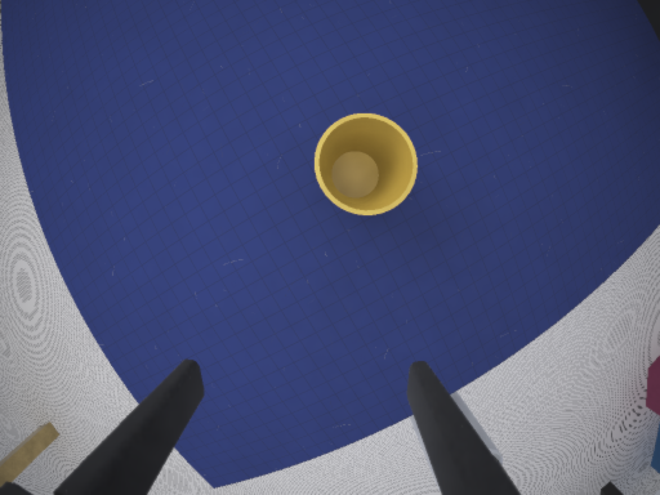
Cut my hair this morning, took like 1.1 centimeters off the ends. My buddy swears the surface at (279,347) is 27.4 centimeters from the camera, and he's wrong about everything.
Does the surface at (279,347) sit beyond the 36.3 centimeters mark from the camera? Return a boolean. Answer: false
